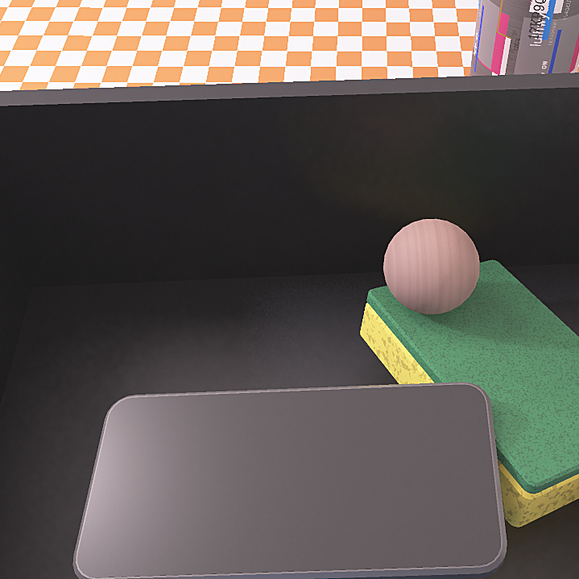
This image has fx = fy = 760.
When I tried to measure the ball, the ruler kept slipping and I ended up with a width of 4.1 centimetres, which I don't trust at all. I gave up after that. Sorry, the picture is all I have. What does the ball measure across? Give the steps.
Distance from the camera ≈ 30.6 cm
Endpoints: (383, 266), (479, 266)
Span in the image = 479 - 383 = 96 px
Real span = distance from the camera · span in the image / focal length = 30.6 · 96 / 760 = 3.9 cm
